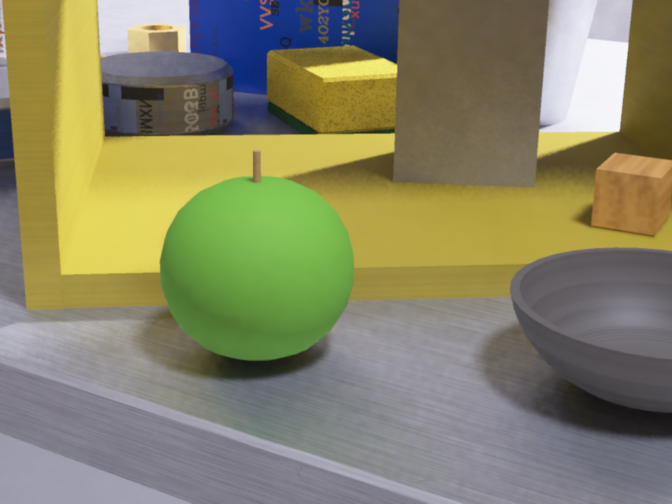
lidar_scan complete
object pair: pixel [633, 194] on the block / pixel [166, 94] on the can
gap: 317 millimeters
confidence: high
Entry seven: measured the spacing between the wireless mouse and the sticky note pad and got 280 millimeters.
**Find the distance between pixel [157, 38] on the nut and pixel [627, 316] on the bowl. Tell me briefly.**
624 millimeters

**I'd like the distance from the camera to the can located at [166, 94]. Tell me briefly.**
The camera is 723 millimeters from the can located at [166, 94].

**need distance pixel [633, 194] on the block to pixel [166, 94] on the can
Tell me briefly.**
It comes to 317 millimeters.

